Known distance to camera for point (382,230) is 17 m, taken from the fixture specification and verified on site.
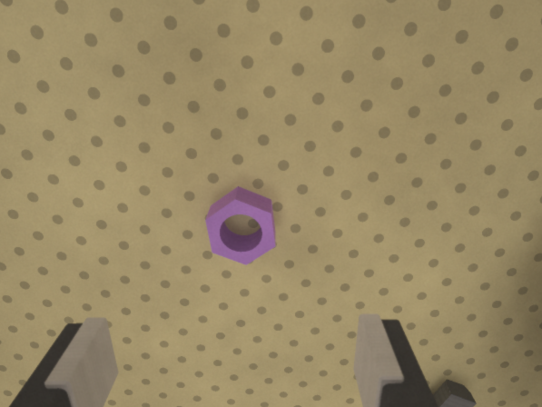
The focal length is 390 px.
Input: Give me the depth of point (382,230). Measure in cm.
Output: Roughly 16.7 cm. The 17 m figure must have the wrong number or unit.
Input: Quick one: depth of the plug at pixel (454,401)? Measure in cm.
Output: Roughly 19.4 cm
